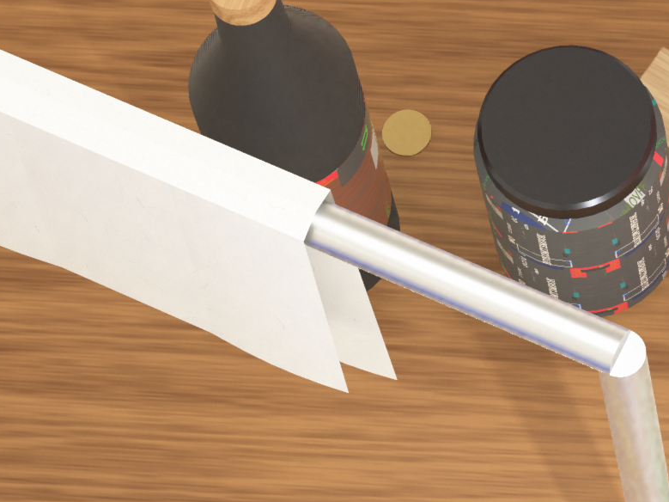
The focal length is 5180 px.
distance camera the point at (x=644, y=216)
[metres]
~2.37 m.
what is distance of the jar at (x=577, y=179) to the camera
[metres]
~2.33 m.
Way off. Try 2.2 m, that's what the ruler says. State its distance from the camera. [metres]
2.2 m.
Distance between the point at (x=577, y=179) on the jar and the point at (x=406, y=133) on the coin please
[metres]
~0.17 m.
